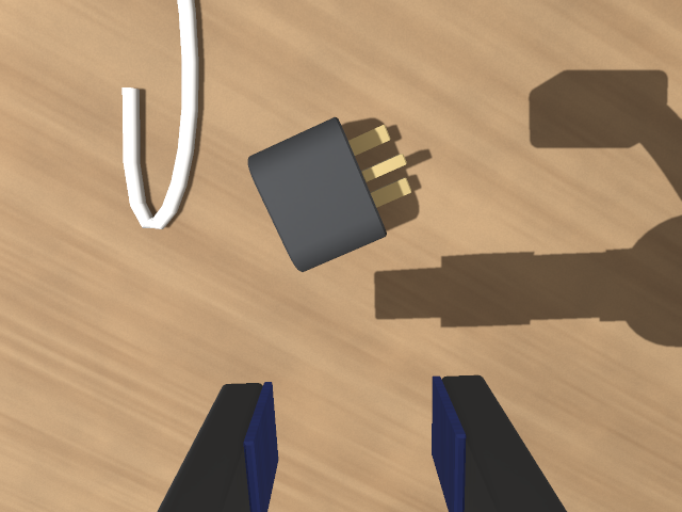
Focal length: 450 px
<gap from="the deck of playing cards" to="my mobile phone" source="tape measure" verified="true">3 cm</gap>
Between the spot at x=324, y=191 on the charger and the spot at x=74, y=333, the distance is 14.2 cm.
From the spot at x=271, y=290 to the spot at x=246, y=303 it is 1.3 cm.
